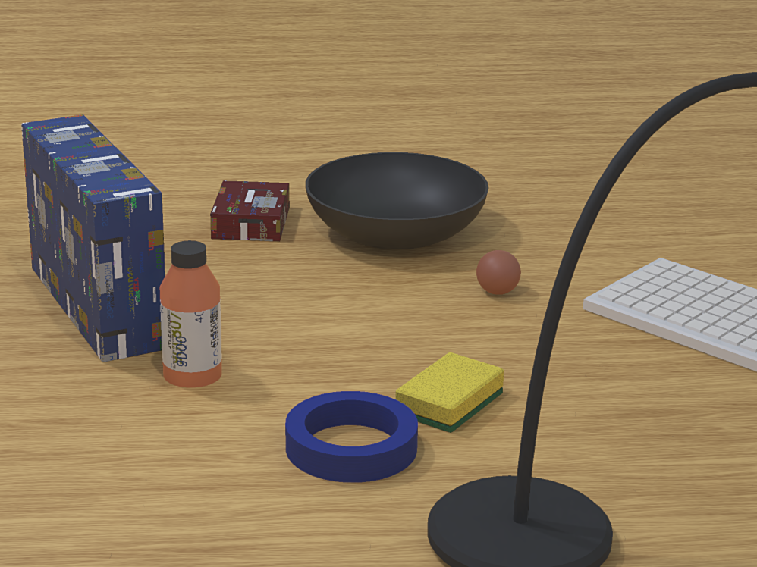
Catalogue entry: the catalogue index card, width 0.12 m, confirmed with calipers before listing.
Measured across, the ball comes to 0.04 m.
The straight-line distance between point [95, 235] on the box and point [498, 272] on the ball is 0.4 m.
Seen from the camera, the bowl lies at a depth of 1.88 m.
